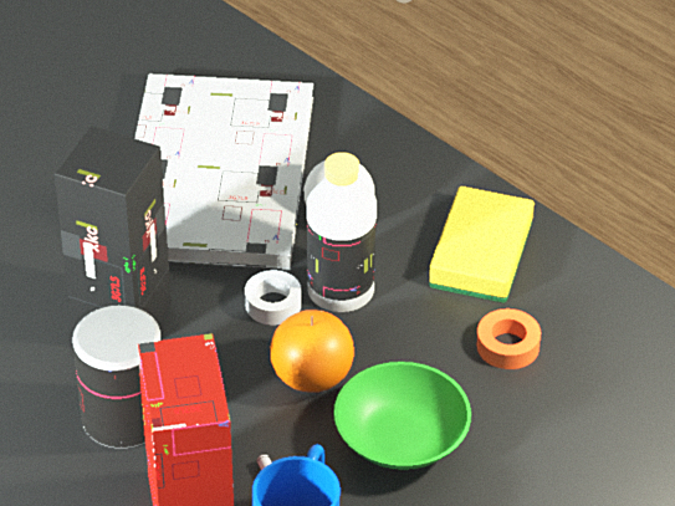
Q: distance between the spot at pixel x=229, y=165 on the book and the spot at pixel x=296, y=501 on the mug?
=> 0.43 meters
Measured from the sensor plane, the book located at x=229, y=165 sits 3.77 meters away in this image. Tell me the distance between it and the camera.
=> 3.77 meters
